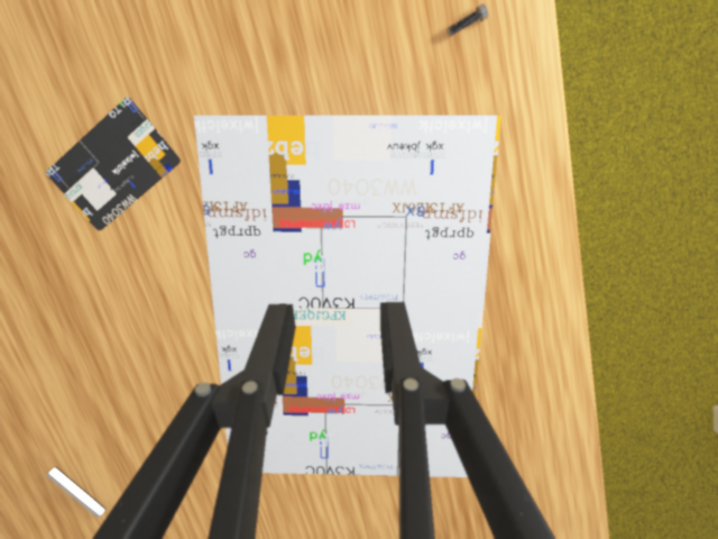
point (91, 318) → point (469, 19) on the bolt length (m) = 0.35
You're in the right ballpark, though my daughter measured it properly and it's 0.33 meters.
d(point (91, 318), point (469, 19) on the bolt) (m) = 0.33
